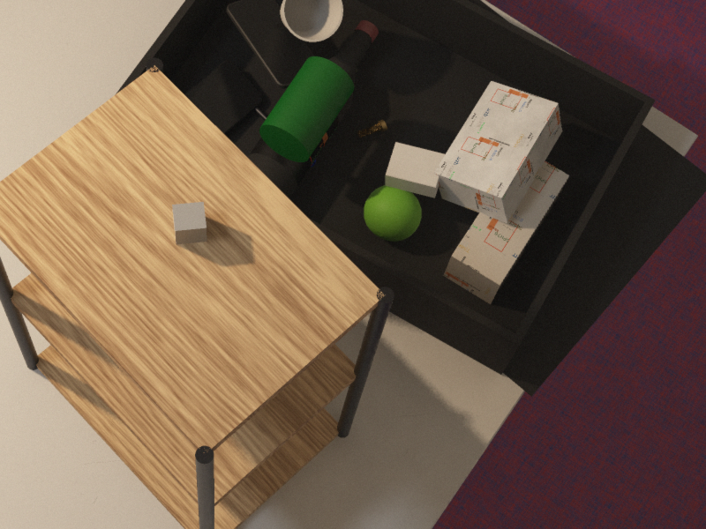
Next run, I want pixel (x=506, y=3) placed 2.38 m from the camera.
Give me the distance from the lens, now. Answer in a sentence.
It's 2.98 m away.

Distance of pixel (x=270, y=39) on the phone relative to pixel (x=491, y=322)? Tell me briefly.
Looks like 0.49 m.

